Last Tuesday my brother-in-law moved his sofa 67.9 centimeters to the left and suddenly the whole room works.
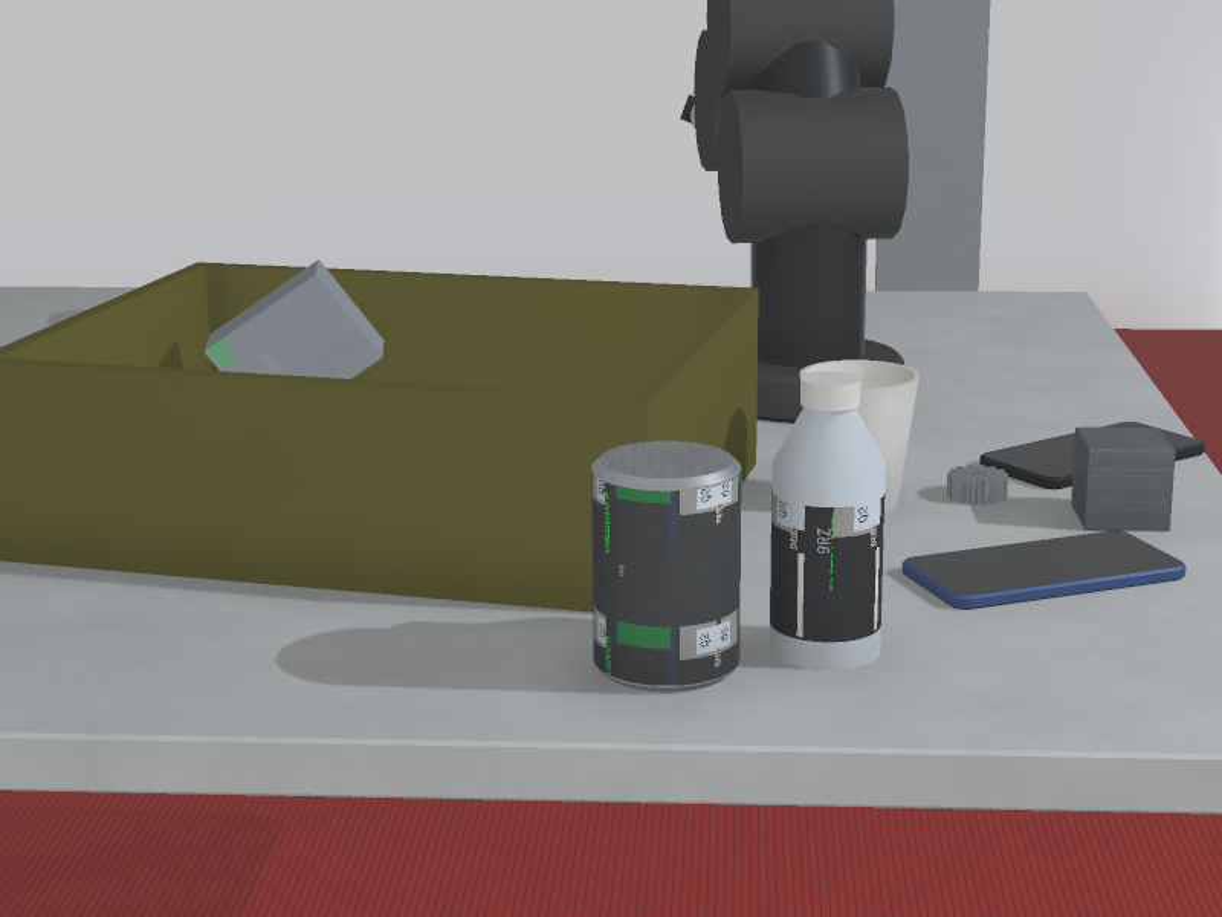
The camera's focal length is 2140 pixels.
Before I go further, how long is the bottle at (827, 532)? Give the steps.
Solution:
Depth ≈ 107.1 cm
Edges: (825, 668), (830, 372)
Size in pixels = sqrt((830 - 825)^2 + (668 - 372)^2) = 296 px
True size = depth * size in pixels / focal length = 107.1 * 296 / 2140 = 14.8 cm
